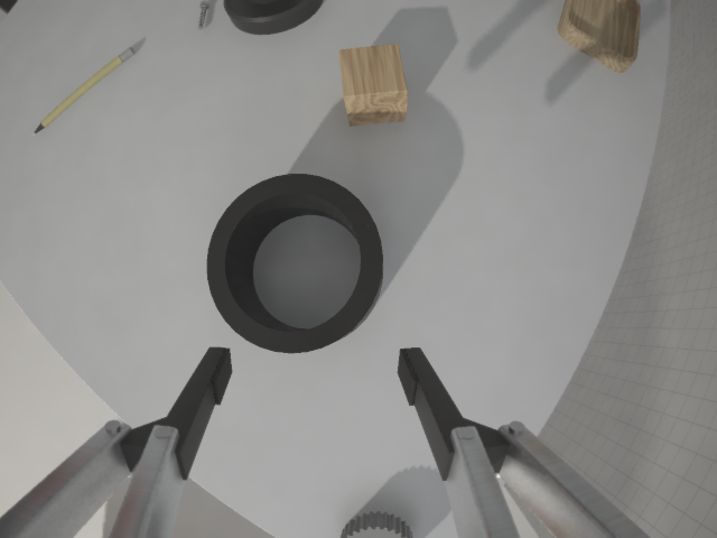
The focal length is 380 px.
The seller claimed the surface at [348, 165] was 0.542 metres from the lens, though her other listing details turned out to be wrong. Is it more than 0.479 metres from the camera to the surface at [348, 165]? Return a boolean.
false

